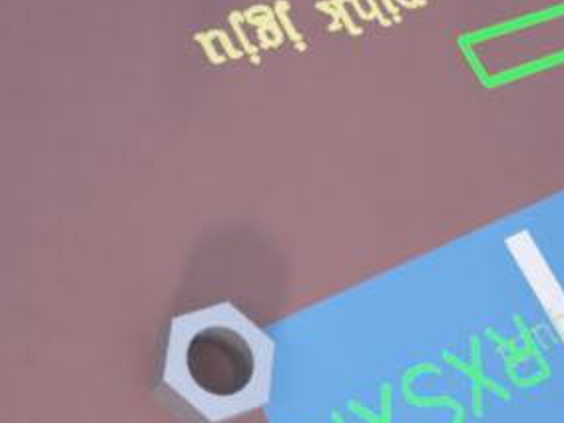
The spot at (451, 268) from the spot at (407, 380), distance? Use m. approximately 0.039 m
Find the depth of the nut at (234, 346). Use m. approximately 0.226 m
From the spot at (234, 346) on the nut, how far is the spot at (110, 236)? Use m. approximately 0.042 m
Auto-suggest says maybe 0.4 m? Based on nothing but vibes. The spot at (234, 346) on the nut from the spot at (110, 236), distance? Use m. approximately 0.042 m
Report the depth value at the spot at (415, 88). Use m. approximately 0.293 m
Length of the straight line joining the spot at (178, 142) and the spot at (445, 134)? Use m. approximately 0.088 m
